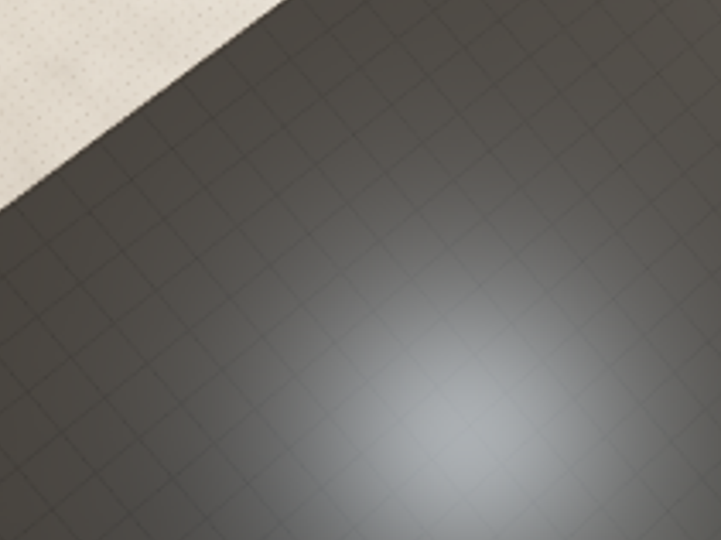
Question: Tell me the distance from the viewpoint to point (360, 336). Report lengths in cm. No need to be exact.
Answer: 28 cm

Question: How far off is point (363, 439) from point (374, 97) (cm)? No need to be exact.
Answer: 9 cm

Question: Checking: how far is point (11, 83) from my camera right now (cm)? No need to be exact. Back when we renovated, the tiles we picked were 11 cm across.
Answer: 111 cm

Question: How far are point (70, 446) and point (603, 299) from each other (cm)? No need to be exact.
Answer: 14 cm

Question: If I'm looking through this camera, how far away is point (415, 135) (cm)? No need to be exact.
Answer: 29 cm

